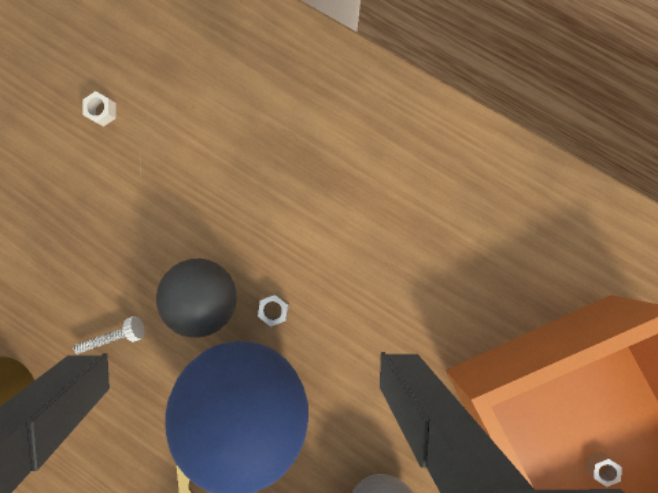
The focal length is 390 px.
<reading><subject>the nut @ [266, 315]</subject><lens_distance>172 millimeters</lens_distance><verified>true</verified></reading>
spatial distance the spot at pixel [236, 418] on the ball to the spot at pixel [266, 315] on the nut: 54 millimeters.
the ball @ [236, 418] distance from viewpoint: 124 millimeters.
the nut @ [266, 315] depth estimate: 172 millimeters.
